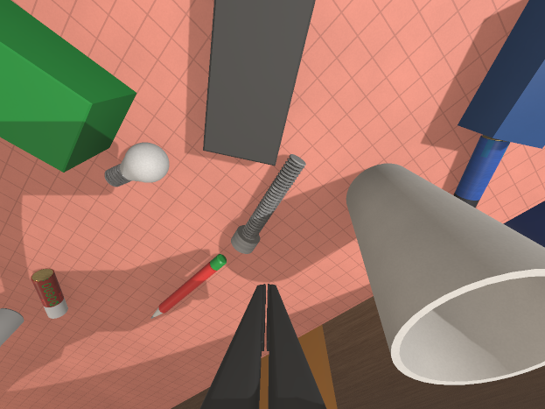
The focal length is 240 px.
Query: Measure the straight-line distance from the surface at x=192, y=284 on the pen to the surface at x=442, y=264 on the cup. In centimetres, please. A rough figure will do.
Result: 18 cm
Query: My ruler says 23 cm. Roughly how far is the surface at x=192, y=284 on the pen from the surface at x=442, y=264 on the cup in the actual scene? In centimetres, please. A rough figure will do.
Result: 23 cm
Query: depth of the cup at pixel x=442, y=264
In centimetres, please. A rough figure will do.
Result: 10 cm
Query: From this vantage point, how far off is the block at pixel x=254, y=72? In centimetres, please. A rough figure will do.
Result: 14 cm
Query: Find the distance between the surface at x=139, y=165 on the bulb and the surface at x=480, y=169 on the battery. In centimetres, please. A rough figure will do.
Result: 25 cm
